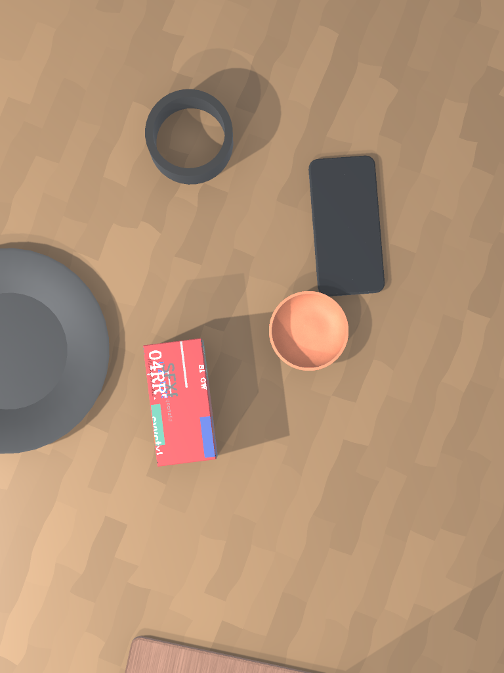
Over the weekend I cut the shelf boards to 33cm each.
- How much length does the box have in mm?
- Roughly 123 mm.
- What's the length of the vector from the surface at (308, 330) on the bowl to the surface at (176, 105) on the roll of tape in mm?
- I get 282 mm.
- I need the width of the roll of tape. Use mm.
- 92 mm wide.
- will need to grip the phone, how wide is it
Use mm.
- The phone: about 73 mm.
